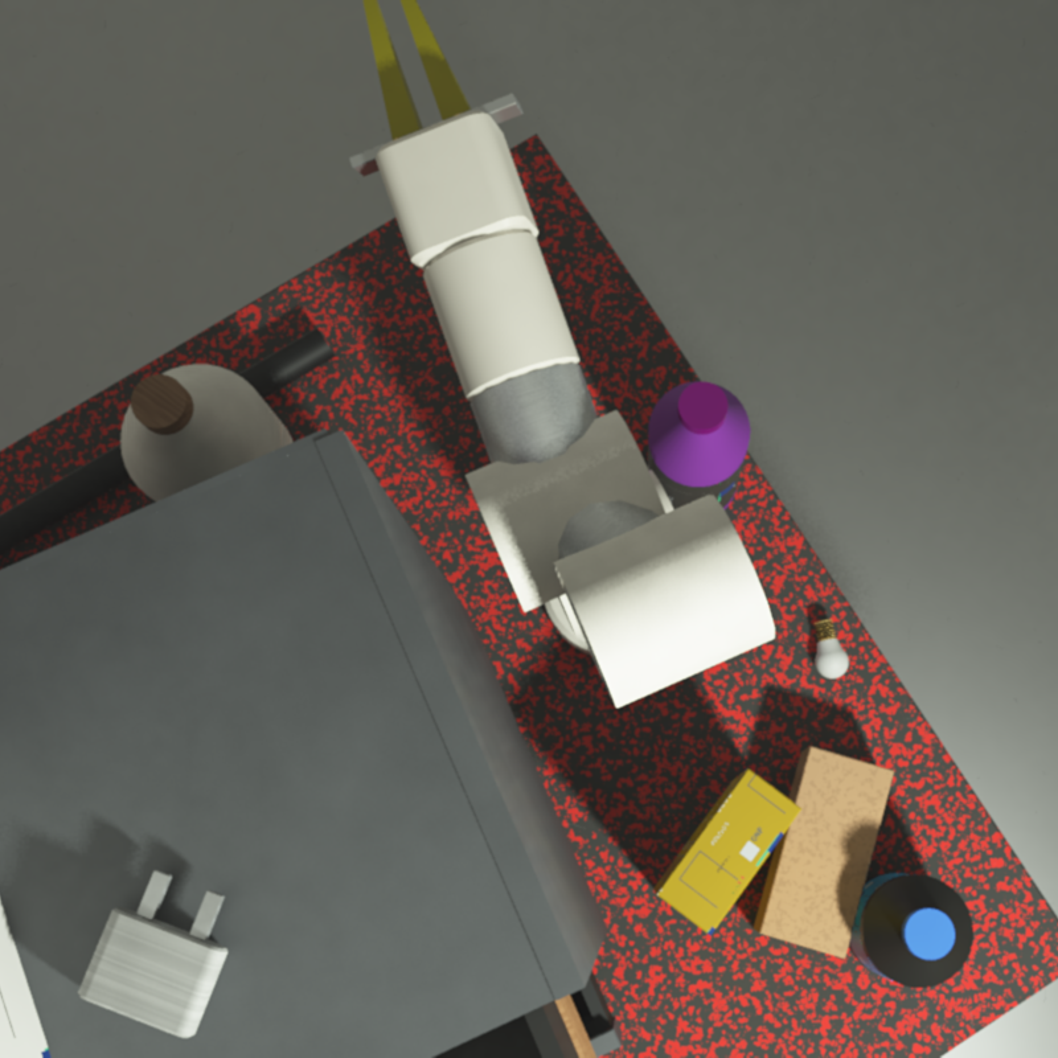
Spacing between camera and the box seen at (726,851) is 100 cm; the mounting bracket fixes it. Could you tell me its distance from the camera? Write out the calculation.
Depth ≈ 100.0 cm (your figure)
No estimate is needed, so the answer is 100.0 cm.
